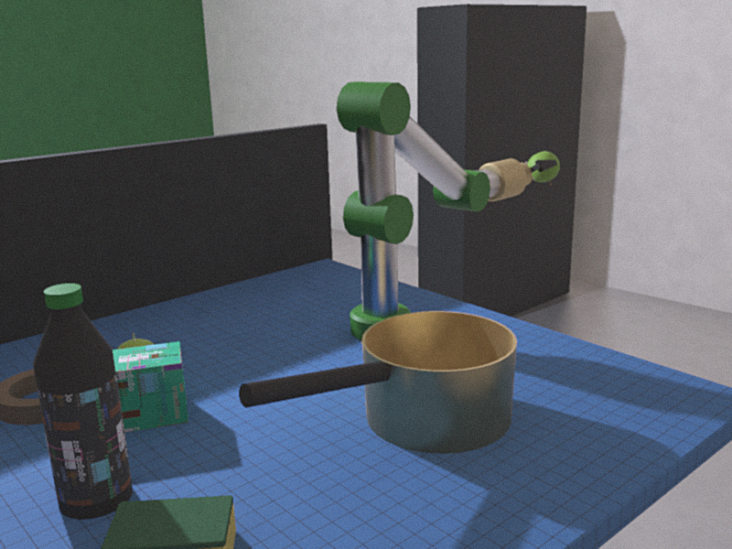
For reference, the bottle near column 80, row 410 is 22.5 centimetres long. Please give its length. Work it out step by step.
Real size = 22.5 cm (from the question)
So the length is 22.5 cm.
